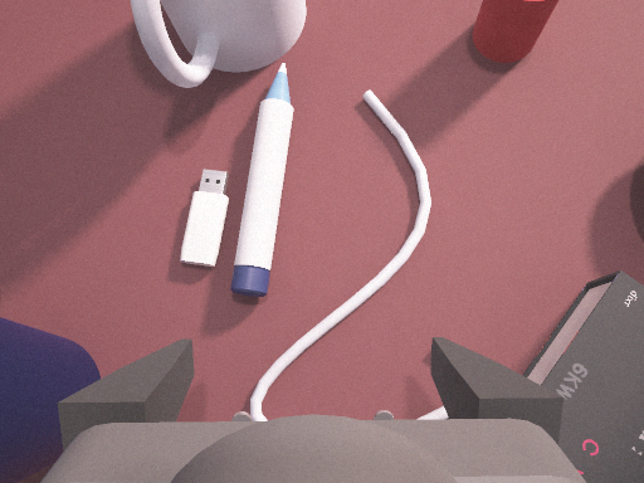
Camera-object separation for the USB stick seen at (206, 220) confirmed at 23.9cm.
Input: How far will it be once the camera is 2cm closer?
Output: 21.9cm.
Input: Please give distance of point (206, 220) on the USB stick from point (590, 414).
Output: 17.7cm.
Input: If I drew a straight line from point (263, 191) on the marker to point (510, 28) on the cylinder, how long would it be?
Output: 13.5cm.
